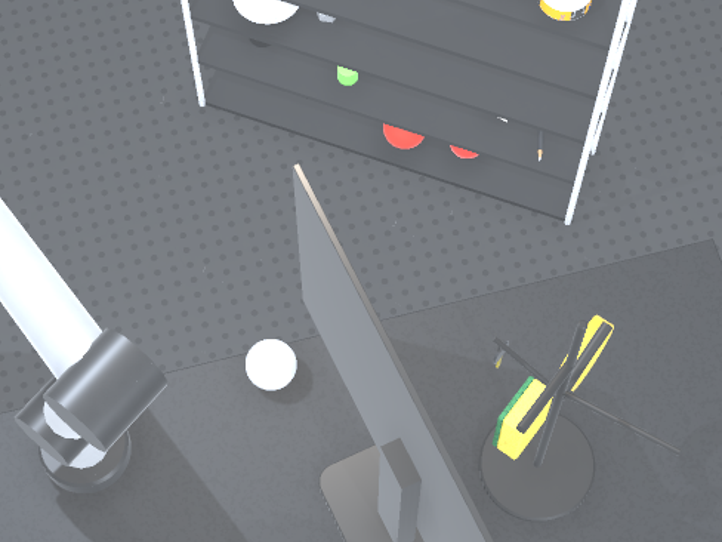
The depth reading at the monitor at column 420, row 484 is 1.92m.
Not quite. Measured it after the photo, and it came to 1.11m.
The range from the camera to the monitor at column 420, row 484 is 1.11m.
